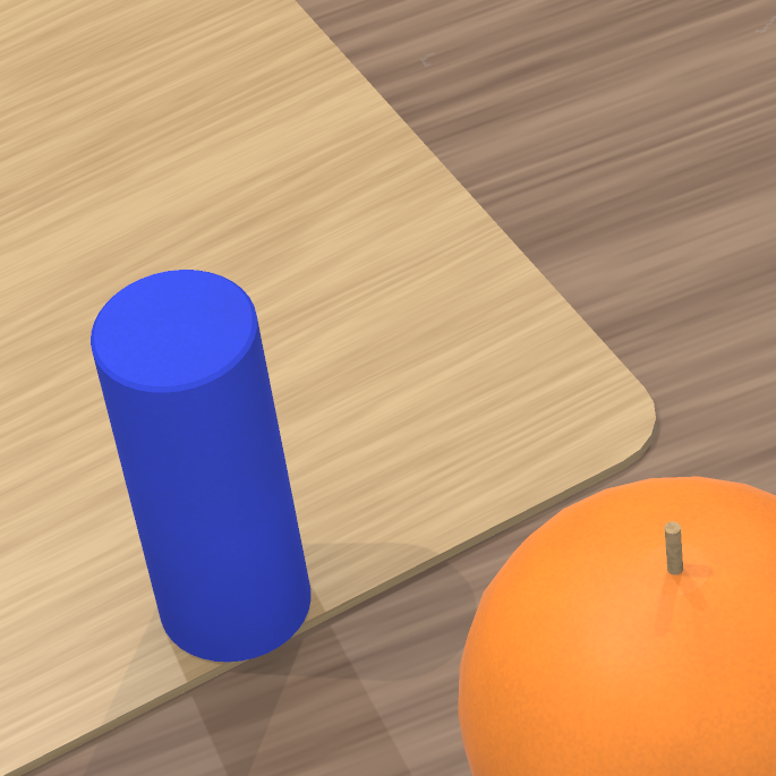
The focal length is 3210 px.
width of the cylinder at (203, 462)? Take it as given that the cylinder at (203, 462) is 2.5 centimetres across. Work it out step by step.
Physical size ≈ 2.5 cm (given)
No estimate is needed, so the answer is 2.5 cm.
